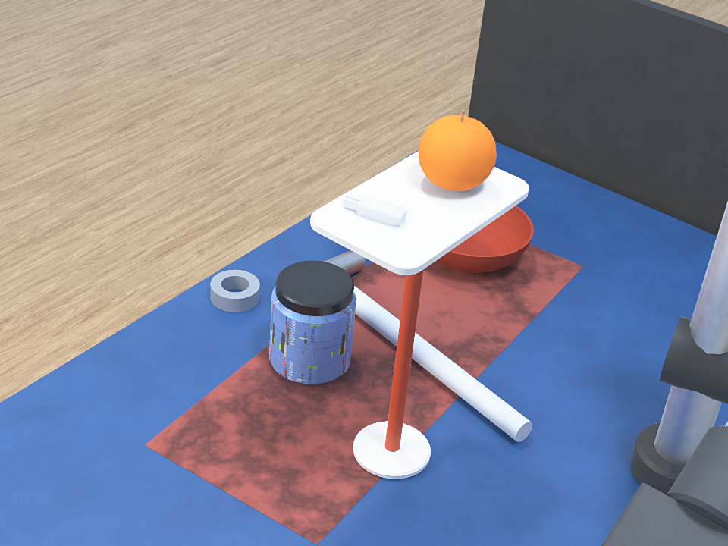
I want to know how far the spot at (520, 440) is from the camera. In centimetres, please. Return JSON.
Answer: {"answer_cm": 122.9}
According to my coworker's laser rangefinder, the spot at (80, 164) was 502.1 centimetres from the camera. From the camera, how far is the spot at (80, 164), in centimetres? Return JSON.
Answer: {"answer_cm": 502.1}
